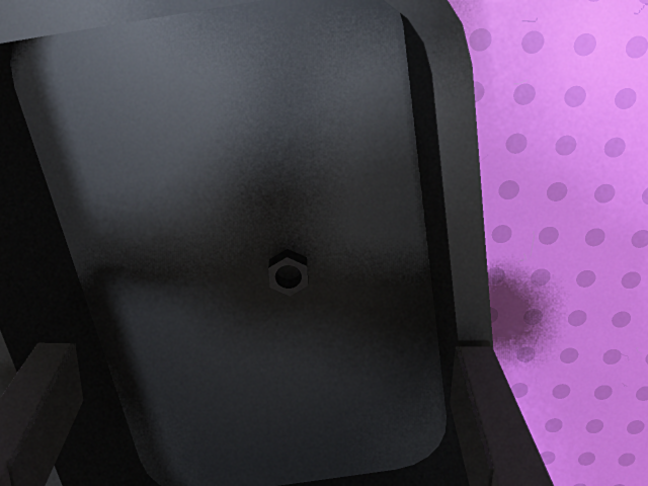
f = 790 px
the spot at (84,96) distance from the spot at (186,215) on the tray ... 3.7 cm
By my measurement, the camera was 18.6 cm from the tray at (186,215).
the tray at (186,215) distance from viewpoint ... 18.6 cm
